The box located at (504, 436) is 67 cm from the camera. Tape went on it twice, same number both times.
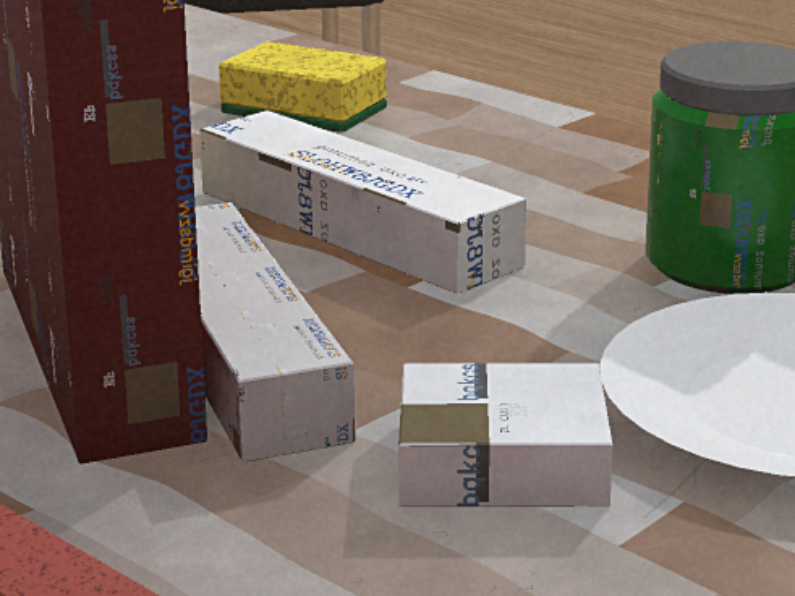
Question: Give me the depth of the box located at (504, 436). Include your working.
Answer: Distance: about 67.0 cm (your figure)
There's nothing to calculate: the depth is 67.0 cm.
